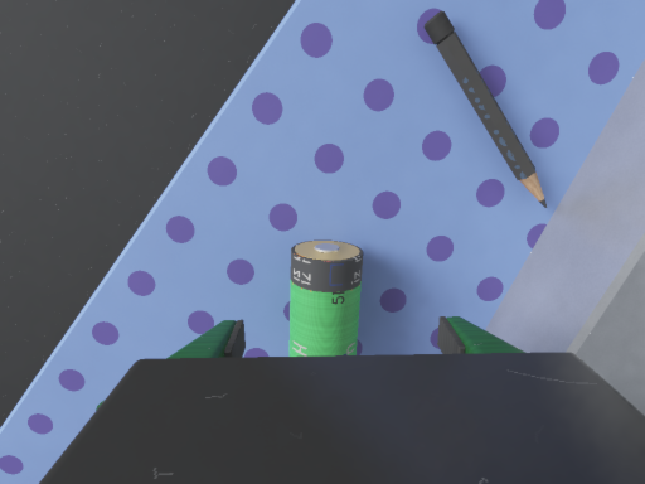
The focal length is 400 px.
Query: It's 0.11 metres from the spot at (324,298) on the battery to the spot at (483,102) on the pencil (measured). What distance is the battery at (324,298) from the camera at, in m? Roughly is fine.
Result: 0.17
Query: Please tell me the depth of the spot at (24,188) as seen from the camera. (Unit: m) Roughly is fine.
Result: 1.04
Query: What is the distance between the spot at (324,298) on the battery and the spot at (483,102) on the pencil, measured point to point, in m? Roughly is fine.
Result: 0.11
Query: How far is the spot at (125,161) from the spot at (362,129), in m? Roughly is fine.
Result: 1.01
